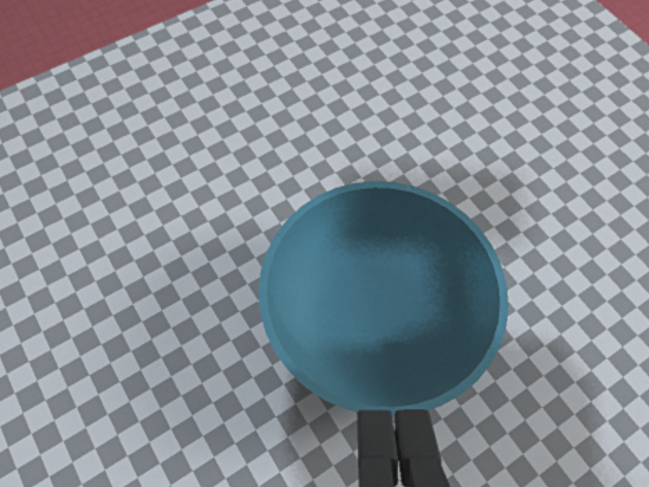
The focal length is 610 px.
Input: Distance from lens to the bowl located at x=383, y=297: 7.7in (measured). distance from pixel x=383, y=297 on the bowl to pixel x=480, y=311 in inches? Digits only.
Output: 1.2
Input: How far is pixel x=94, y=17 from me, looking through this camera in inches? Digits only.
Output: 48.7
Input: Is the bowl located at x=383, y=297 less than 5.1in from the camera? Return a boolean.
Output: False
